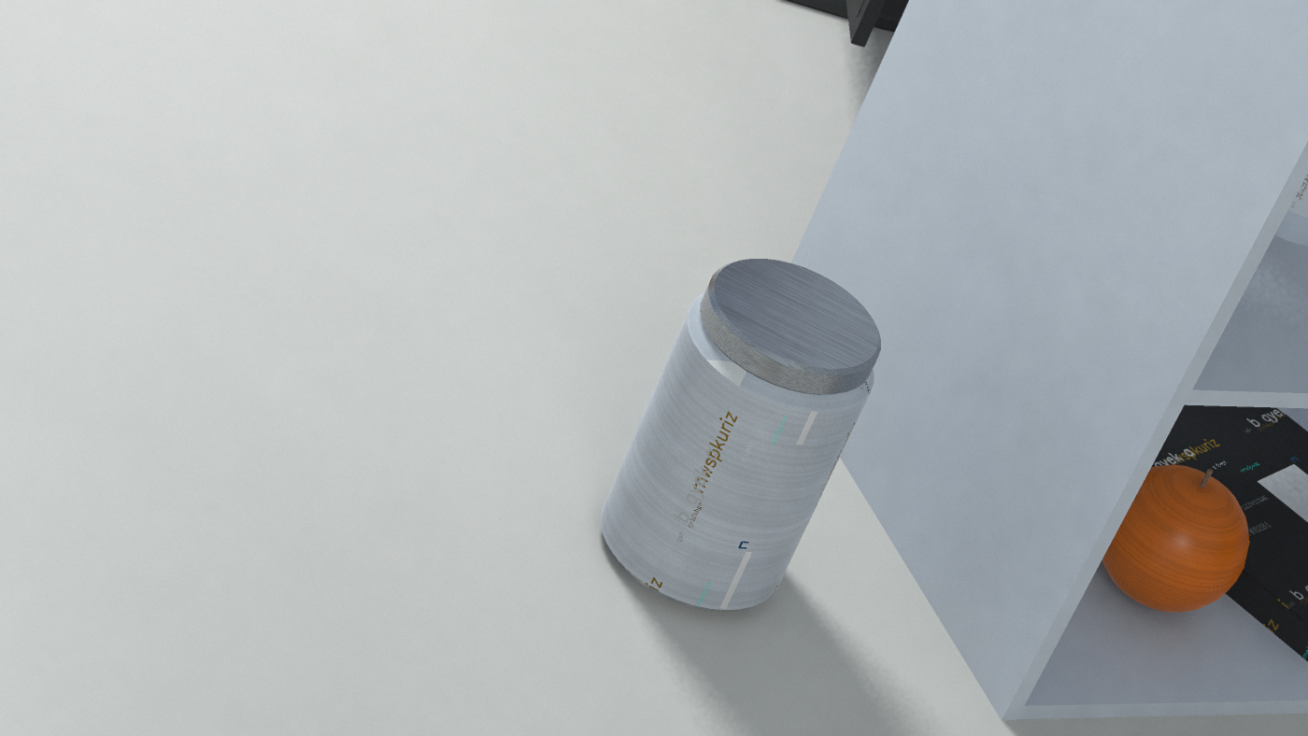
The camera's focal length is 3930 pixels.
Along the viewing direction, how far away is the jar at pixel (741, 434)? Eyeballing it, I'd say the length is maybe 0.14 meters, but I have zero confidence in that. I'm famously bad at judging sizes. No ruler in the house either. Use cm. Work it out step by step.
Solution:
Actual size ≈ 16.3 cm
Edge pixels: (670, 600), (813, 272)
Size in the image = √((813 − 670)² + (600 − 272)²) = 358 px
Distance from the camera = focal length × actual size / size in the image = 3930 × 16.3 / 358 = 178.9 cm
